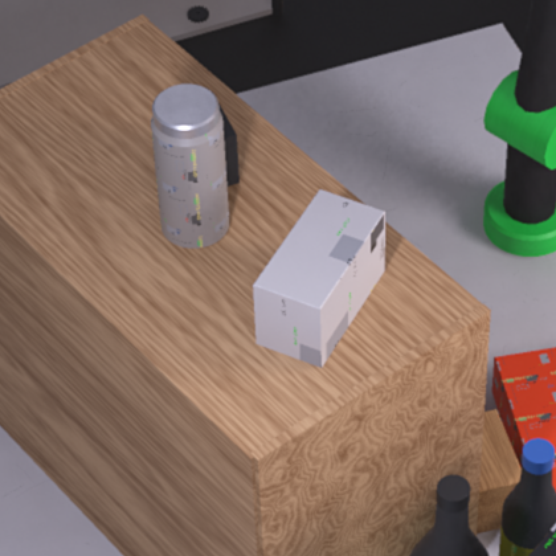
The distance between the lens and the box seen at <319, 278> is 1.95 m.
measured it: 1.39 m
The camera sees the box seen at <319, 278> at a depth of 1.39 m.
